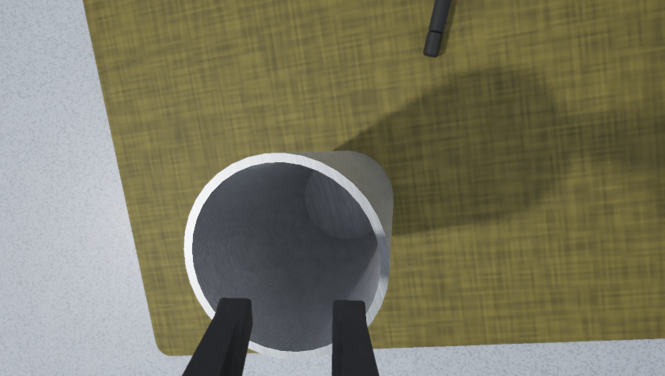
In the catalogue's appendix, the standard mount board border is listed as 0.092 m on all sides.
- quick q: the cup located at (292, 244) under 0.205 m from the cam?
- No
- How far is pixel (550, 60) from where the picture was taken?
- 0.245 m
